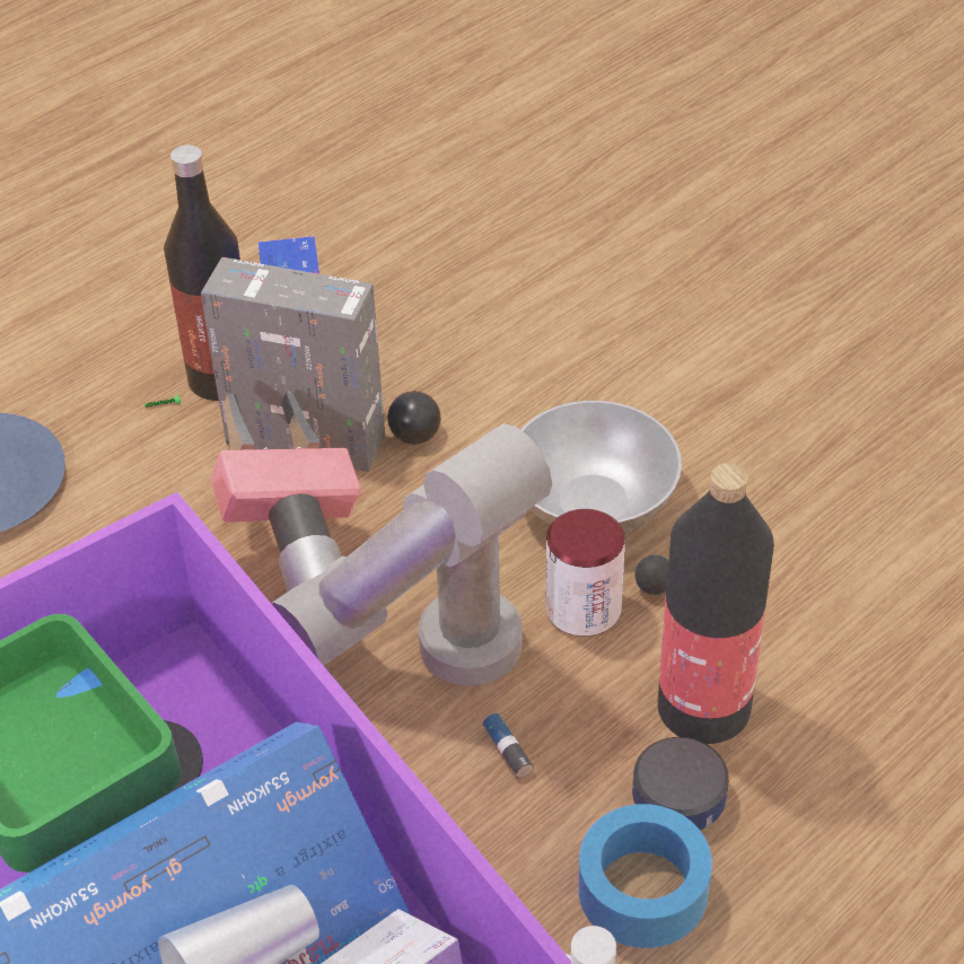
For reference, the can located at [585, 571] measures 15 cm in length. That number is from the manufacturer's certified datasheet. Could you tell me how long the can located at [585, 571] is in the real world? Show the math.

Actual size = 15.0 cm (your figure)
No estimate is needed, so the answer is 15.0 cm.
